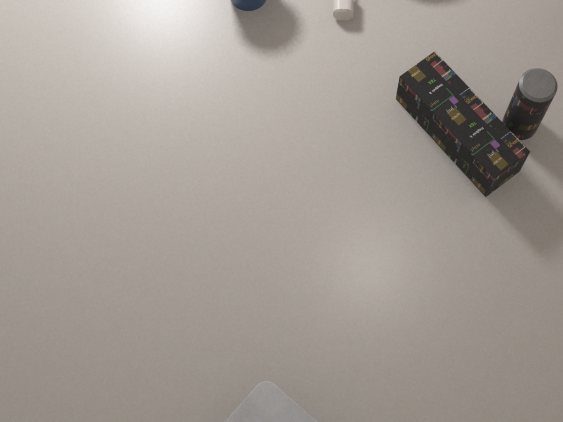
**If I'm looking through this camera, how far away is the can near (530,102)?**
4 feet

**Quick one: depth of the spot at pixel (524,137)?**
5 feet

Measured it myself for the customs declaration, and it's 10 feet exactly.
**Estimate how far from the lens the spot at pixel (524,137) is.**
10 feet

